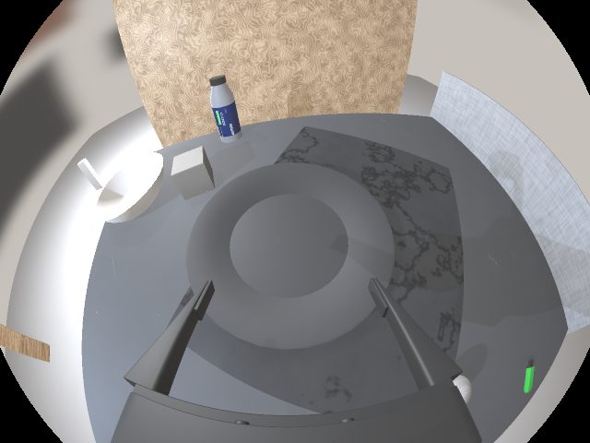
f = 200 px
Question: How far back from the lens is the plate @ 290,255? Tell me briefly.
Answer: Somewhere near 21.8 centimeters.

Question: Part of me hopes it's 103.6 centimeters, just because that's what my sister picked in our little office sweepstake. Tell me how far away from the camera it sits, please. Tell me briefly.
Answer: Depth: 21.8 centimeters.

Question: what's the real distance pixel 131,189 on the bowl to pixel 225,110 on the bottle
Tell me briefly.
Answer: ~24.2 centimeters

